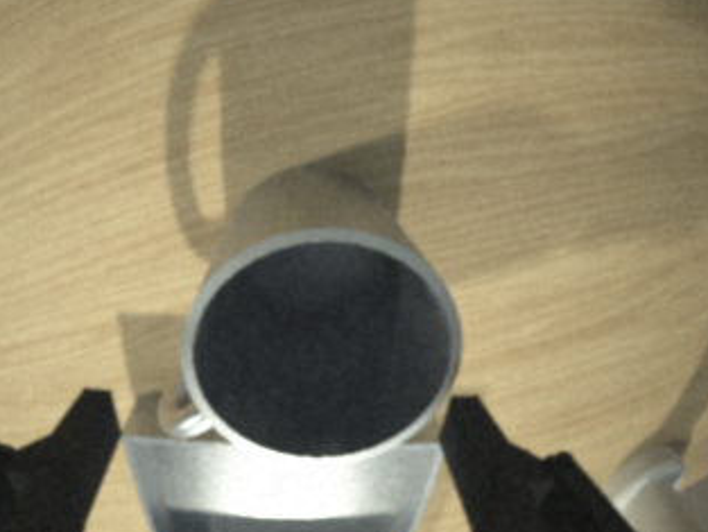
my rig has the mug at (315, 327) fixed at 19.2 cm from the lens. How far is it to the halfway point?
That comes to 9.6 cm.

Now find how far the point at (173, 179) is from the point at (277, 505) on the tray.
A string stretched from the point at (277, 505) on the tray to the point at (173, 179) would measure 20 cm.

